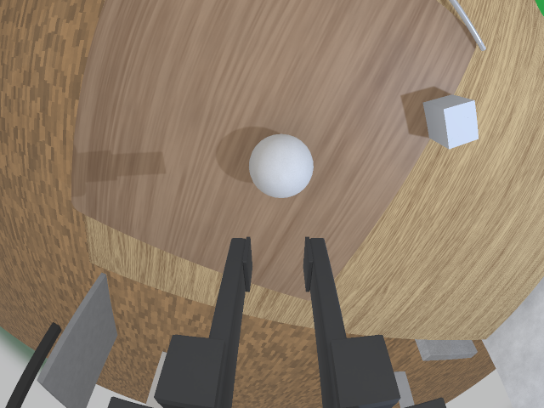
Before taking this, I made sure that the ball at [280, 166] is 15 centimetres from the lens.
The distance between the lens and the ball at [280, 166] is 15 centimetres.
